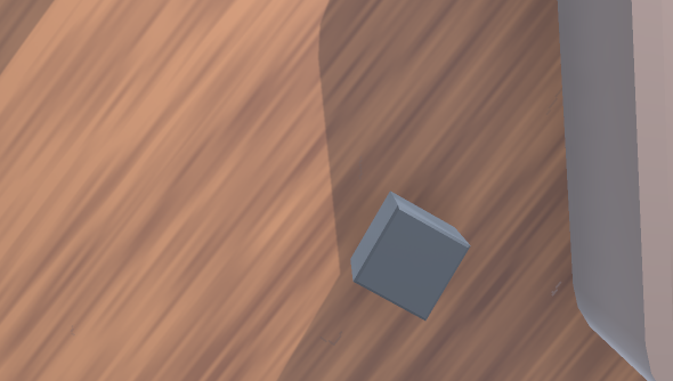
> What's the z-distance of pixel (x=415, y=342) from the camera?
246 mm.
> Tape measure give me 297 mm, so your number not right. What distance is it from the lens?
297 mm.
